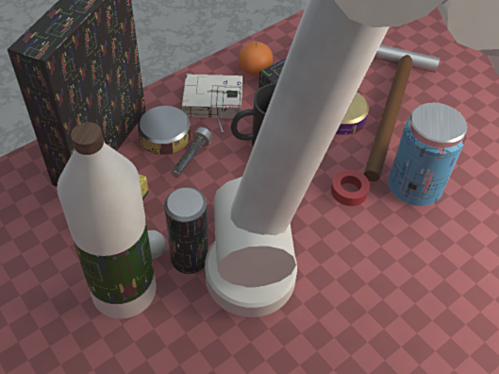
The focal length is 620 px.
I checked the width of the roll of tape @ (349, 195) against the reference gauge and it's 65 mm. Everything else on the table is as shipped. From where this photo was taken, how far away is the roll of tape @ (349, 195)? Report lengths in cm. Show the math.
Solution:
Real size = 6.5 cm (your figure)
Opposite edges: (331, 187), (369, 187)
Apparent size = 369 - 331 = 38 px
Depth = focal length * real size / apparent size = 620 * 6.5 / 38 = 106.1 cm
